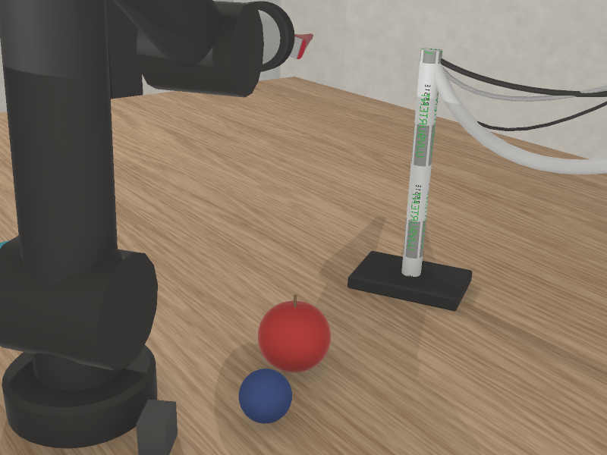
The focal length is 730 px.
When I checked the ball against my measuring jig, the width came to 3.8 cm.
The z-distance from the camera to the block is 49.5 cm.
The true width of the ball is 3.8 cm.
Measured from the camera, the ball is 52.4 cm away.
